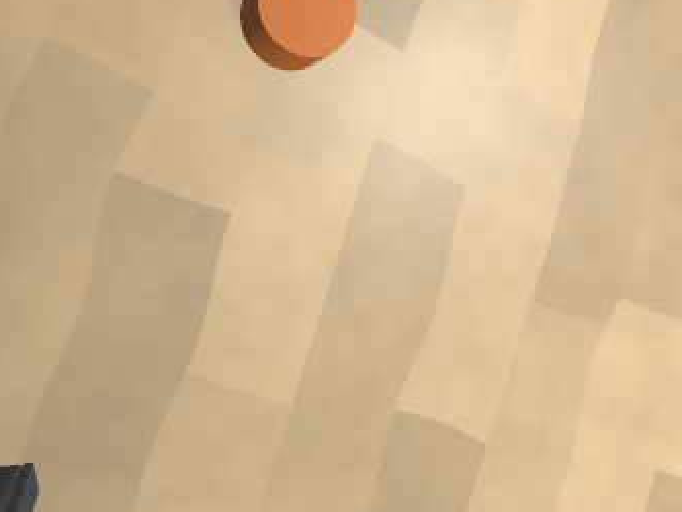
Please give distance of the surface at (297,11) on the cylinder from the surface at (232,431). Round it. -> 7 inches
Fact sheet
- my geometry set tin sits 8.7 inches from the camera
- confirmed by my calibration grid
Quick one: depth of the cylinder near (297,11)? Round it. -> 13 inches
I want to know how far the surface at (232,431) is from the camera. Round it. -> 14 inches
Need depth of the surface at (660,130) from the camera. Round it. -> 18 inches
